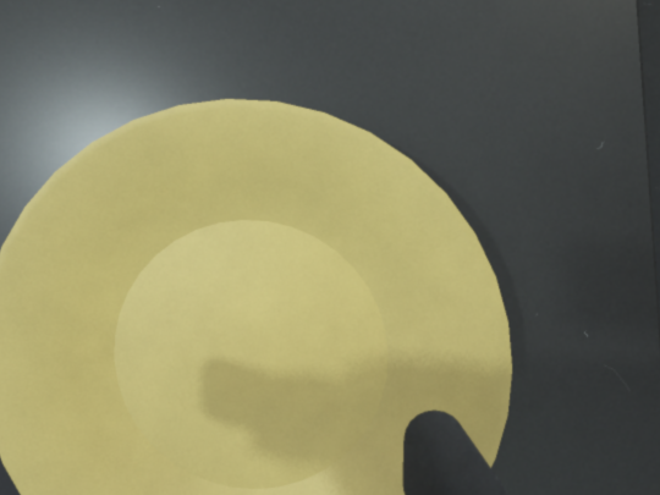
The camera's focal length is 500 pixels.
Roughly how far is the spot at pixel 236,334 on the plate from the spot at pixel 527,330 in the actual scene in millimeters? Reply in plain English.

approx 111 mm

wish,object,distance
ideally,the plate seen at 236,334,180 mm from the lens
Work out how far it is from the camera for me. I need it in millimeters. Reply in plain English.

It's 190 mm away.

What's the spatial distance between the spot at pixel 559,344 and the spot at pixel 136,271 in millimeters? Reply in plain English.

Approximately 163 mm.

